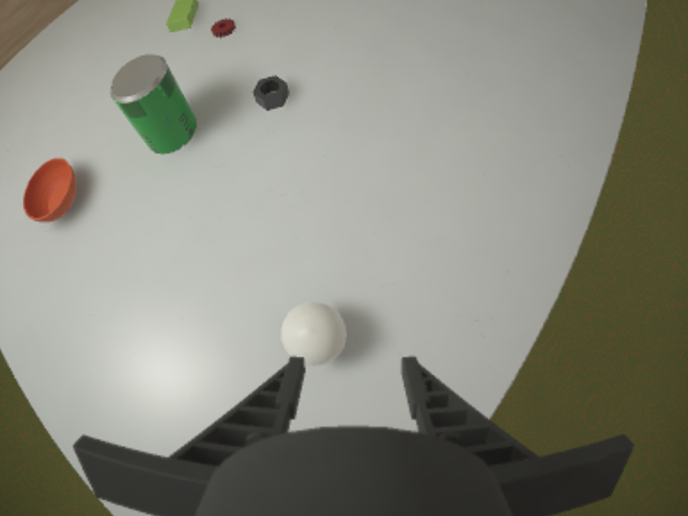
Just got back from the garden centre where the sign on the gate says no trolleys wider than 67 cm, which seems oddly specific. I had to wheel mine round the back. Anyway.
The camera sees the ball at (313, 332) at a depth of 31 cm.
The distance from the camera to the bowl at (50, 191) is 43 cm.
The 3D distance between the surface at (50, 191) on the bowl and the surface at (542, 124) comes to 67 cm.
